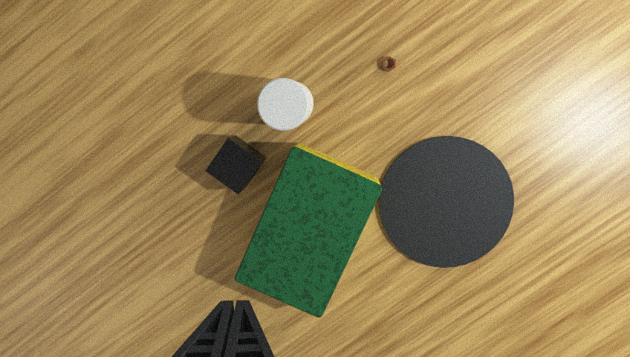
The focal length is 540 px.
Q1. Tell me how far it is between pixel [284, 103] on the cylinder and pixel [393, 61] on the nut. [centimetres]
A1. 10cm

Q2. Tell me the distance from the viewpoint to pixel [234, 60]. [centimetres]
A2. 40.3cm

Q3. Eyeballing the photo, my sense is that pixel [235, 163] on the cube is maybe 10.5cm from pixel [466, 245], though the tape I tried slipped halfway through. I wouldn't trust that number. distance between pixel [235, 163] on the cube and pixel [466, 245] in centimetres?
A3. 18.6cm

